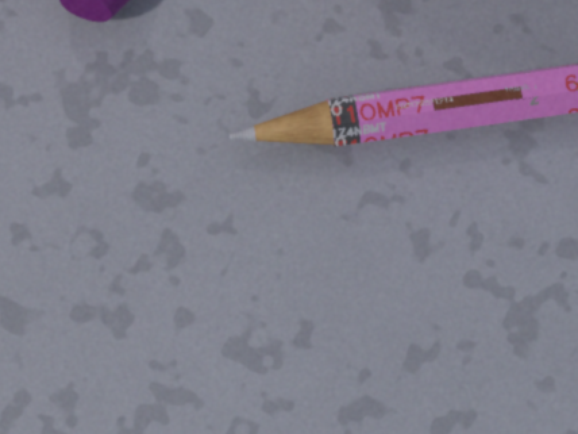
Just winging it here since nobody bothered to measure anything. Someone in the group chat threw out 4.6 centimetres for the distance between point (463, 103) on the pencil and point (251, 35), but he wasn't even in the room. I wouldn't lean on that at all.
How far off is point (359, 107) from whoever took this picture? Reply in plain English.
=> Point (359, 107) has a depth from the camera of 37.3 centimetres.
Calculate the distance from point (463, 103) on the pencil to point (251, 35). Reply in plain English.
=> The segment joining point (463, 103) on the pencil and point (251, 35) has a length of 4.8 centimetres.
